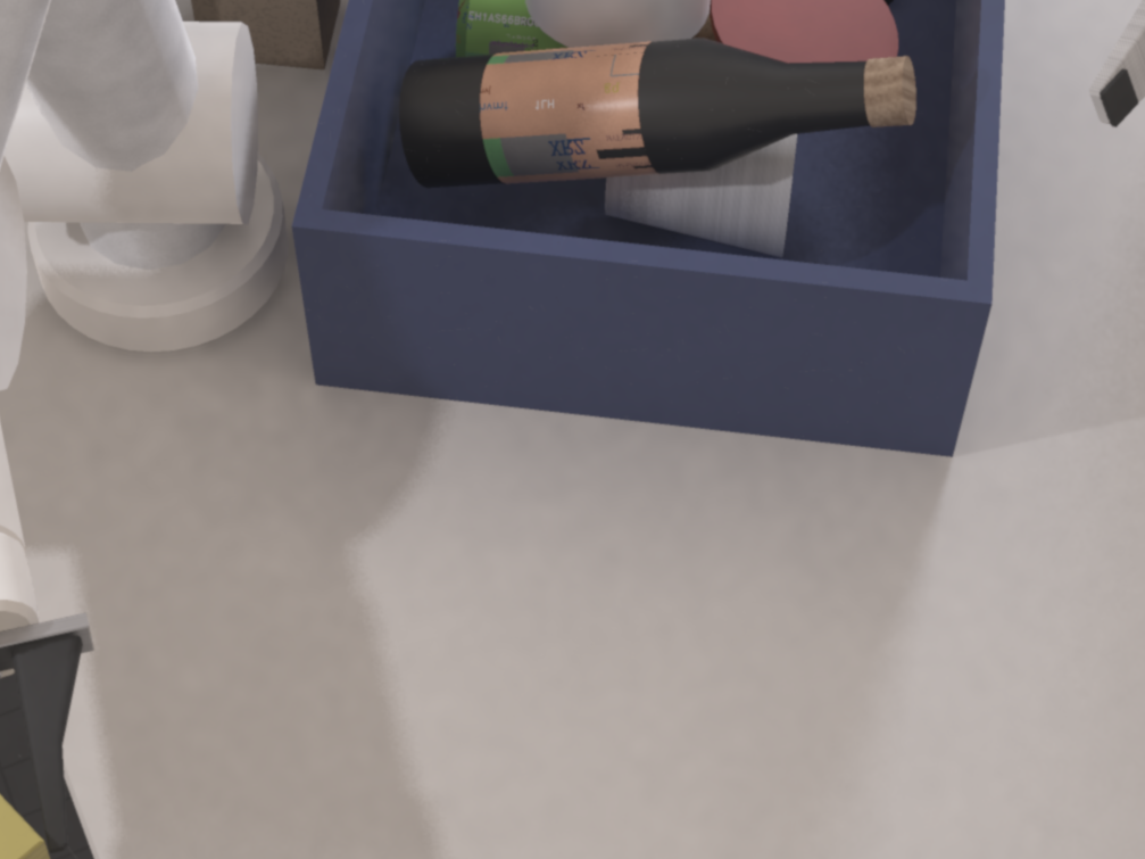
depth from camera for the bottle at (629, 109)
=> 105.6 cm
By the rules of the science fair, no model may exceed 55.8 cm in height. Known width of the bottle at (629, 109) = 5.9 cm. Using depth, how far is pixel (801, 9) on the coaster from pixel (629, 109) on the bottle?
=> 14.3 cm
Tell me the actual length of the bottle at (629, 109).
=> 23.7 cm
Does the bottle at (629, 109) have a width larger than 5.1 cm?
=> Yes
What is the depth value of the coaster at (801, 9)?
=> 115.9 cm
